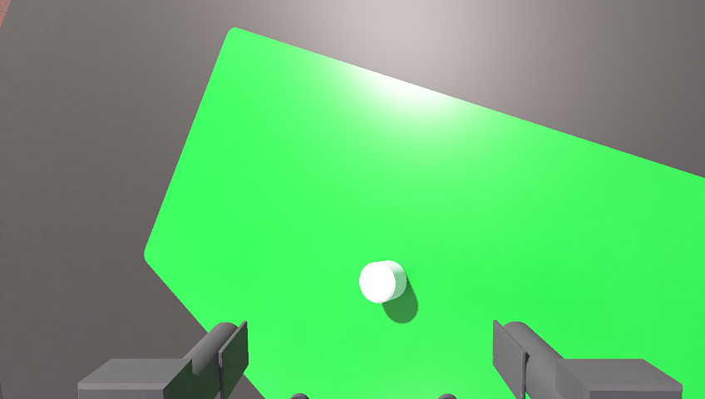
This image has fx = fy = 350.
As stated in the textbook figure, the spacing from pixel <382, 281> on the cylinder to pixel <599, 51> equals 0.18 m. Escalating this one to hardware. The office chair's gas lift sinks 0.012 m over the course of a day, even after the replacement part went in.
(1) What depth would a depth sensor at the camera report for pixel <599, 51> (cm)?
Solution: 19.2 cm from the camera.
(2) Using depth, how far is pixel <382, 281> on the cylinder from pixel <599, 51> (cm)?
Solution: It comes to 18 cm.
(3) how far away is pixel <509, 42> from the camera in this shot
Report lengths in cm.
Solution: Depth: 21.7 cm.
